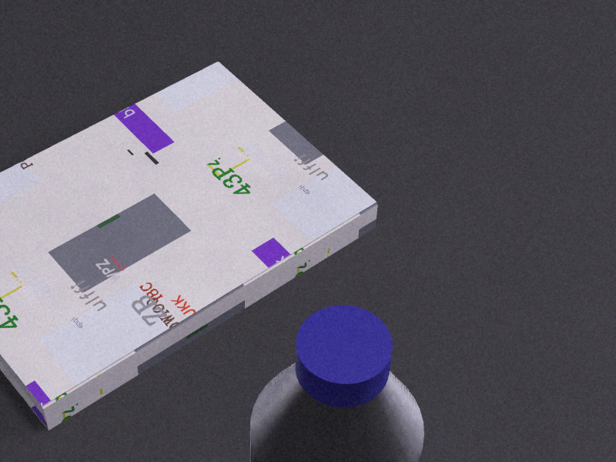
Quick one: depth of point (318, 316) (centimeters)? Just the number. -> 40.1
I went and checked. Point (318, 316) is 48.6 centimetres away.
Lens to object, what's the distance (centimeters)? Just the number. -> 48.6
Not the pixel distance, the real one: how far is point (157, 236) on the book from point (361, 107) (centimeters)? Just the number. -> 18.3
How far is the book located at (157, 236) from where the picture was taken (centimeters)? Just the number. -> 73.4
